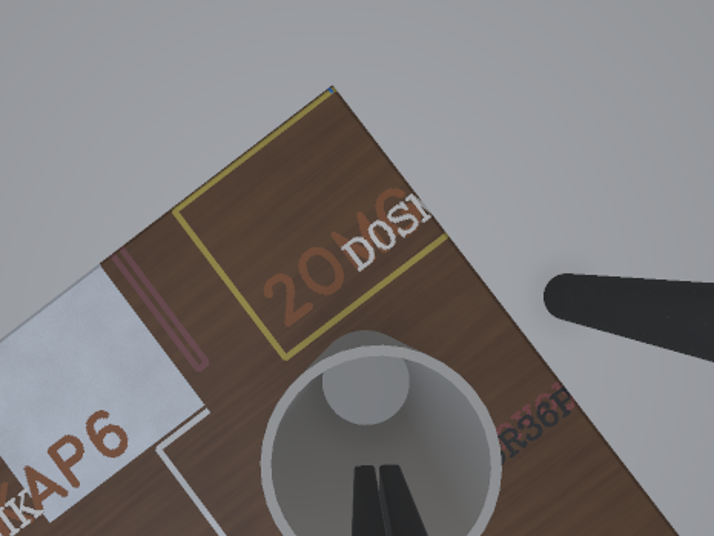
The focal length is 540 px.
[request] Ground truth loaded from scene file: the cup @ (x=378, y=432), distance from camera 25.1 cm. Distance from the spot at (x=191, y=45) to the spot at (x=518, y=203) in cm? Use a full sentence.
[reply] The direct distance between the spot at (x=518, y=203) and the spot at (x=191, y=45) works out to 70.5cm.
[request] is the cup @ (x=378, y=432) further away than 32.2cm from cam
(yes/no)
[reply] no
